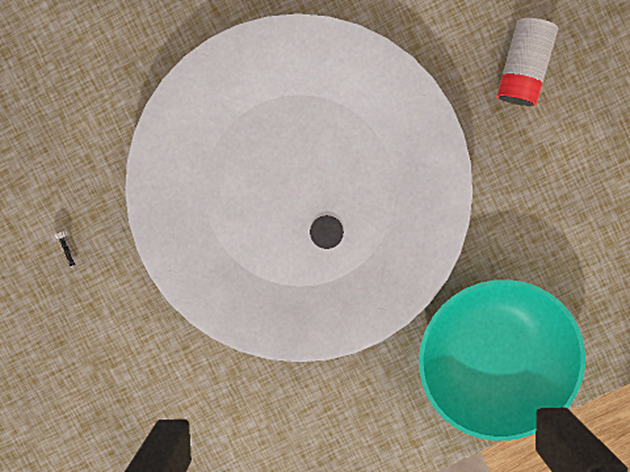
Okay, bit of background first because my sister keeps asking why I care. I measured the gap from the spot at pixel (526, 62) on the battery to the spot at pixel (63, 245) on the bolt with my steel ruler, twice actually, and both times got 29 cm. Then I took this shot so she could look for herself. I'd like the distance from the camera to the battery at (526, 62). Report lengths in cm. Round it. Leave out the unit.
33
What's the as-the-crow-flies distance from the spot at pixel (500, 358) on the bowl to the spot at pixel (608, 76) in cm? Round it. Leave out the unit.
18
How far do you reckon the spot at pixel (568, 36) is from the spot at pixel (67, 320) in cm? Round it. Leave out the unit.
35
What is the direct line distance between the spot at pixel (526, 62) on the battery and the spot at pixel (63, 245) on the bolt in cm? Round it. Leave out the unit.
29
